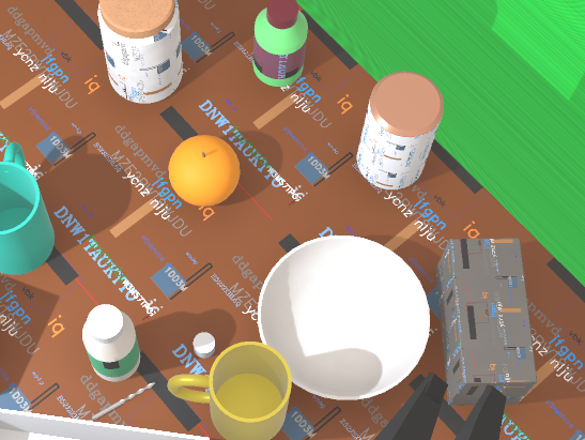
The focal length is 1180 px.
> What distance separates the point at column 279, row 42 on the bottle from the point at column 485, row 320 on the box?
~32.5 cm
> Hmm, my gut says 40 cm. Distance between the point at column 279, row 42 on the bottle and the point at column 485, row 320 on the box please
~32.5 cm
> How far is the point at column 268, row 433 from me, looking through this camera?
~102.4 cm
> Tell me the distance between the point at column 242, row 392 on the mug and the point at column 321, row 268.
~13.8 cm
